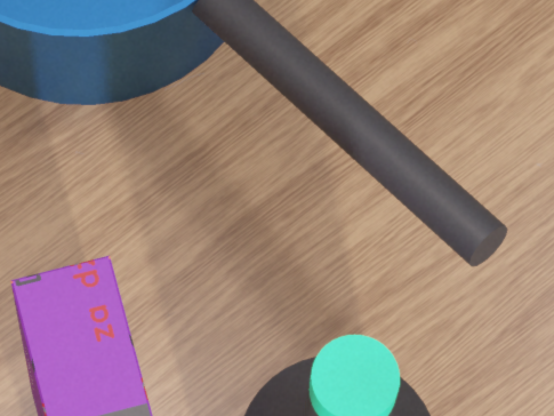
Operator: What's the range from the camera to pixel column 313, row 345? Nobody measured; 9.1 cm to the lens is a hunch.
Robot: 132.4 cm
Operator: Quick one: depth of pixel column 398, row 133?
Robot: 123.8 cm
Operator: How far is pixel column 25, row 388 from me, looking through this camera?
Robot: 131.4 cm
